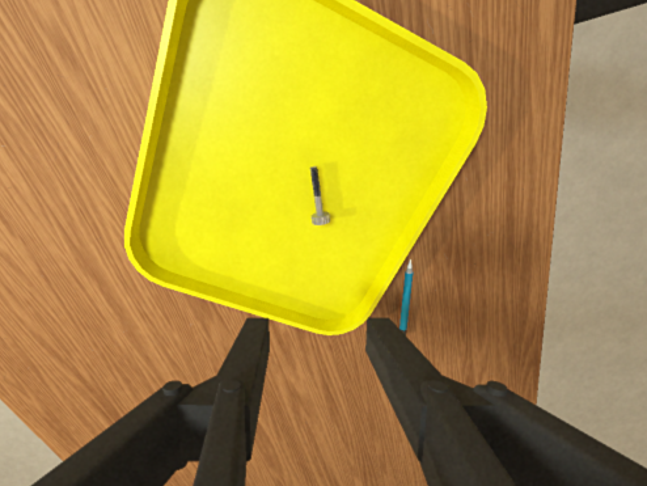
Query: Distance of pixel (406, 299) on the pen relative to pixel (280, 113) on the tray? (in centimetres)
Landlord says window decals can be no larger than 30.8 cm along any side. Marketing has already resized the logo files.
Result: It's about 24.9 cm.
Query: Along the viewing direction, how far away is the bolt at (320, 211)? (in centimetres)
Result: 31.4 cm or so.
